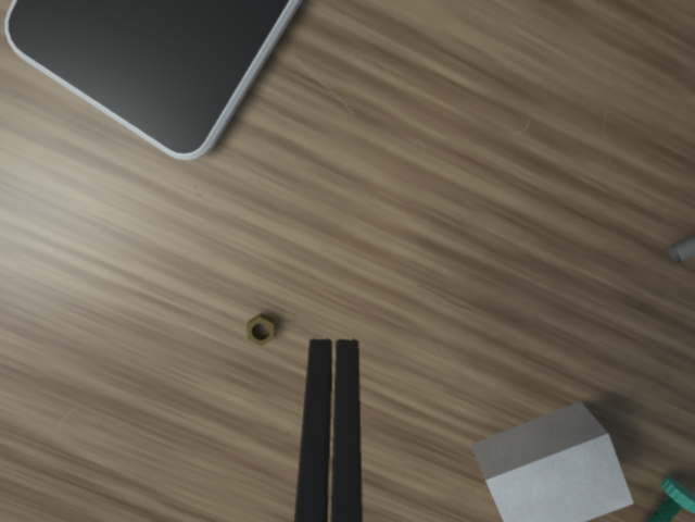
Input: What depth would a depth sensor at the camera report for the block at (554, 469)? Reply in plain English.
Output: The z-distance from the camera to the block at (554, 469) is 0.182m.
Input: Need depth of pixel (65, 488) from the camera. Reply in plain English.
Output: Pixel (65, 488) has a depth from the camera of 0.207m.
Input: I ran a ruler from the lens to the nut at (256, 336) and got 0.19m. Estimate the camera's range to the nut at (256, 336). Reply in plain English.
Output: The nut at (256, 336) is at a depth of 0.19m.
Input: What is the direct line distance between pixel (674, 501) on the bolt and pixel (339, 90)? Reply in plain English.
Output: The 3D distance between pixel (674, 501) on the bolt and pixel (339, 90) comes to 0.2m.
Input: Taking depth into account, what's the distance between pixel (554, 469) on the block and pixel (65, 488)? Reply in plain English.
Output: From pixel (554, 469) on the block to pixel (65, 488) it is 0.188m.
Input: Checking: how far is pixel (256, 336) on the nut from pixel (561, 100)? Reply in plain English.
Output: A string stretched from pixel (256, 336) on the nut to pixel (561, 100) would measure 0.133m.
